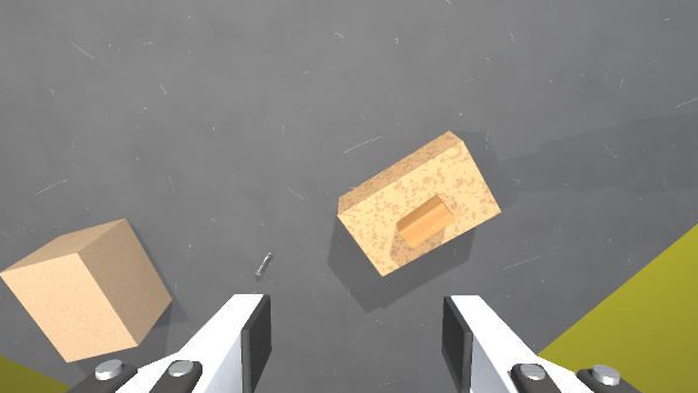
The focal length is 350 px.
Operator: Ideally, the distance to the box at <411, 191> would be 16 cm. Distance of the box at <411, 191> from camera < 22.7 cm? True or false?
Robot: false
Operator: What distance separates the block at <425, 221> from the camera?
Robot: roughly 29.8 cm
